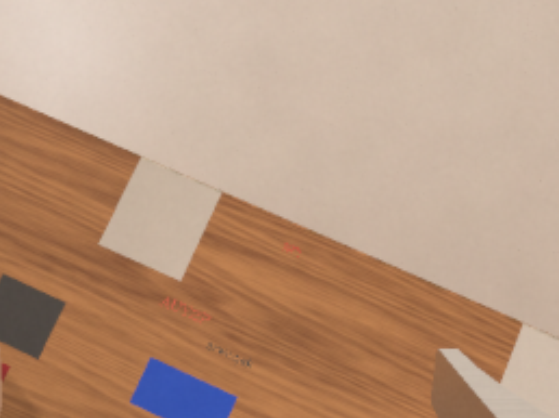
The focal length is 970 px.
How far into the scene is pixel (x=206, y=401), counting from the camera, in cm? 47.2
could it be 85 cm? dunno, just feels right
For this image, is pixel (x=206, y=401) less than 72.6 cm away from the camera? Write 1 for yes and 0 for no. 1
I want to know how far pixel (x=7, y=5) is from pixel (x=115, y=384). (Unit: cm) 90.2
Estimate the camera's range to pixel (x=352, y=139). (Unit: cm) 125.6
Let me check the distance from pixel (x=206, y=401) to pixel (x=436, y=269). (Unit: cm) 78.2
